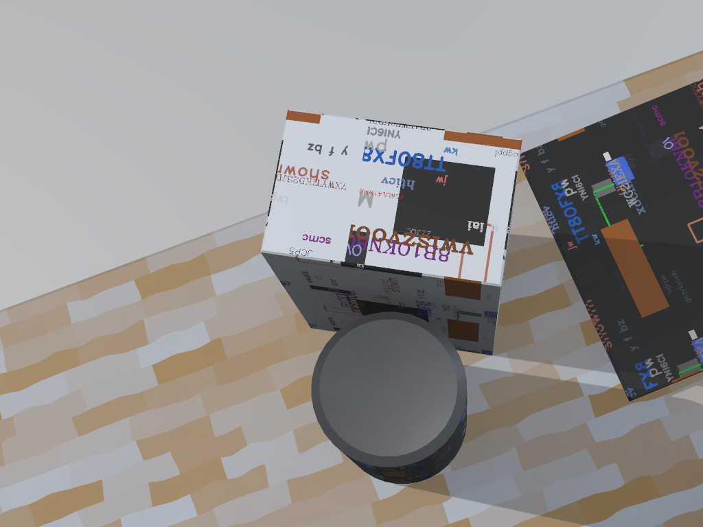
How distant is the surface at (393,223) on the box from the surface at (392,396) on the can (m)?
~0.077m
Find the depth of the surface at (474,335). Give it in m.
~0.588m
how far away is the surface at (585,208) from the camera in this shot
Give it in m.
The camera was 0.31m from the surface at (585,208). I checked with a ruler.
0.31m
